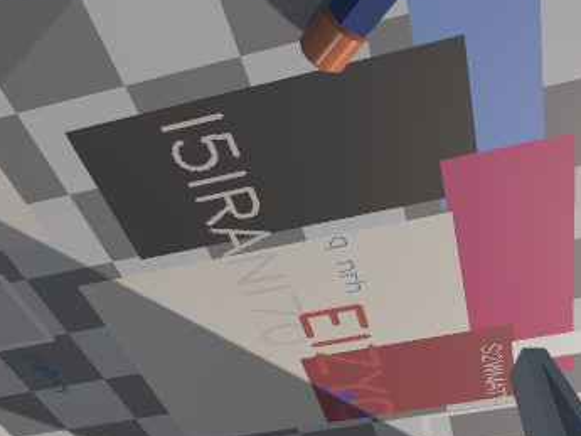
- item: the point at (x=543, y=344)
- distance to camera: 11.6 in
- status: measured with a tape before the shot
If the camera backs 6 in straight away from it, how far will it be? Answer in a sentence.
Going by the figure you gave, it's 17.6 in.

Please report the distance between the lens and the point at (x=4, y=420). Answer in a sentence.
The depth is 12.8 in.

